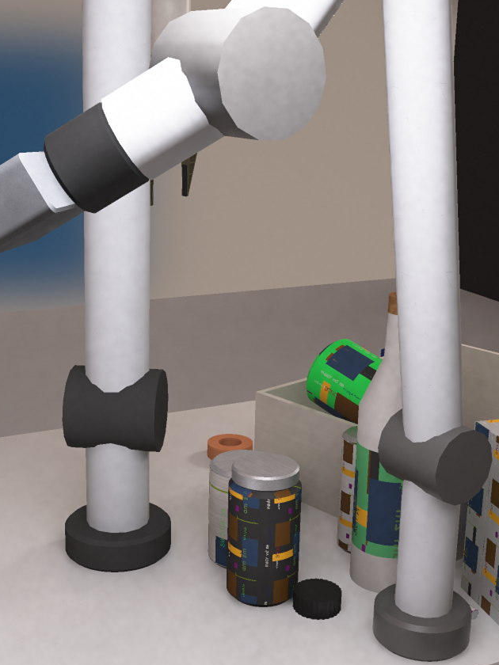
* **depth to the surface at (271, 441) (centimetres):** 123
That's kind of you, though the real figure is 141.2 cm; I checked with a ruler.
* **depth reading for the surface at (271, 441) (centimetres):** 141.2
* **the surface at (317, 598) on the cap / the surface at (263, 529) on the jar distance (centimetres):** 10
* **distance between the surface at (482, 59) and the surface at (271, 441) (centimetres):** 613.1
